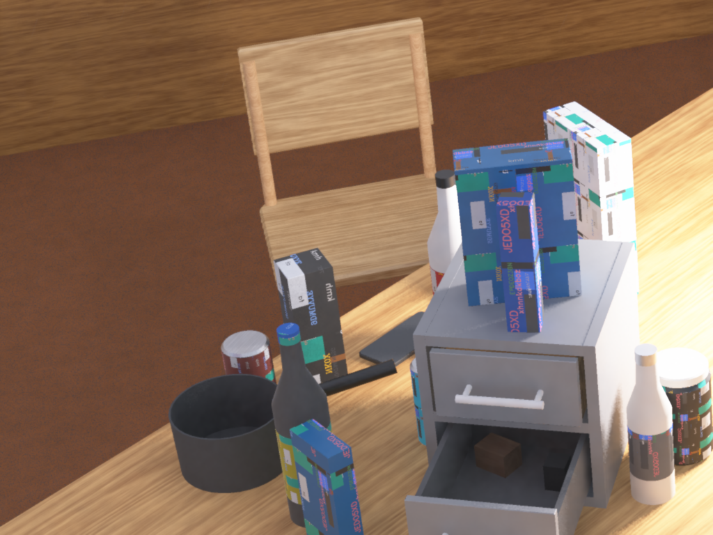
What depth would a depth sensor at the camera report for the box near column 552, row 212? 8.3 ft.
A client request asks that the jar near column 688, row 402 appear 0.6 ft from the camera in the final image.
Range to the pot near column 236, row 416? 9.4 ft.
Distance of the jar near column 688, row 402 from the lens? 8.5 ft.
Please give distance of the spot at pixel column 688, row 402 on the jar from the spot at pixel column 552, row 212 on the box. 1.1 ft.
